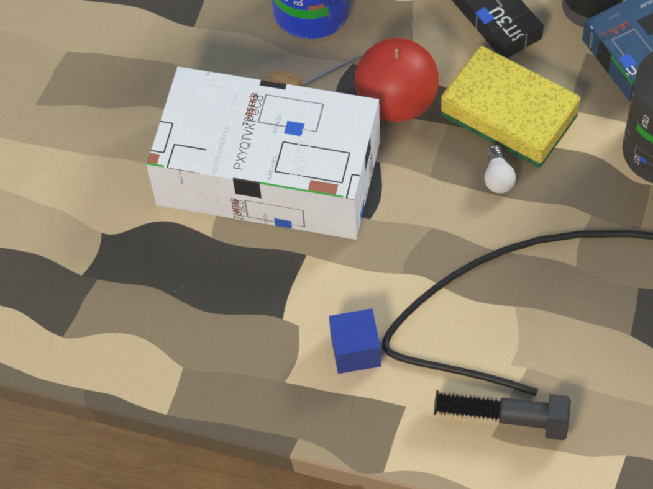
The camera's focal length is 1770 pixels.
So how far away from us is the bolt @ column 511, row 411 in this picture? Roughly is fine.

1.3m

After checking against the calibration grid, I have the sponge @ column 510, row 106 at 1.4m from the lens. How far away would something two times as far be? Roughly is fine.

2.8m

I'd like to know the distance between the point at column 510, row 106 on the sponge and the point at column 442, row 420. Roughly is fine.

0.3m

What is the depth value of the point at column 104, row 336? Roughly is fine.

1.3m

